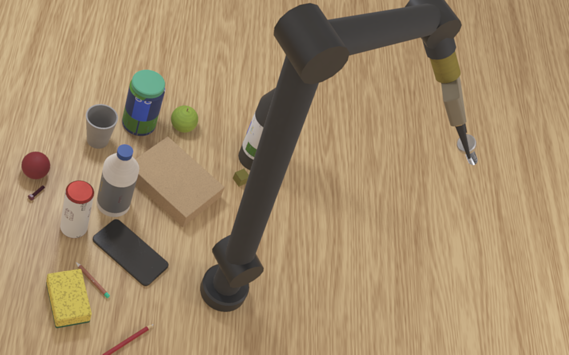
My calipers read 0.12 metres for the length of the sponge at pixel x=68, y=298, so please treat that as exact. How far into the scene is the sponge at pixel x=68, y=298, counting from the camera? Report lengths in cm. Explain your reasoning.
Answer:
Real size = 12.0 cm (as stated)
Edges: (63, 271), (74, 325)
Apparent size = √((74 - 63)² + (325 - 271)²) = 55 px
Focal length ≈ 870 px
Depth = focal length × real size / apparent size = 870 × 12.0 / 55 = 189.8 cm
